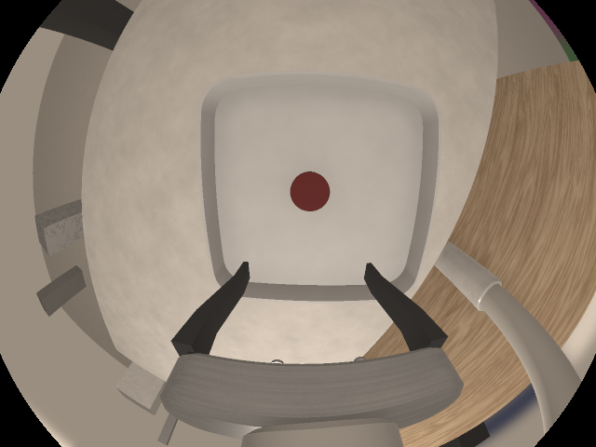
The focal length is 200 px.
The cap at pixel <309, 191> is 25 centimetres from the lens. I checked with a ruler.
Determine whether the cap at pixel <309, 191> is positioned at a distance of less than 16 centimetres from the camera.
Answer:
no
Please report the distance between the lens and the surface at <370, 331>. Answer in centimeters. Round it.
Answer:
35
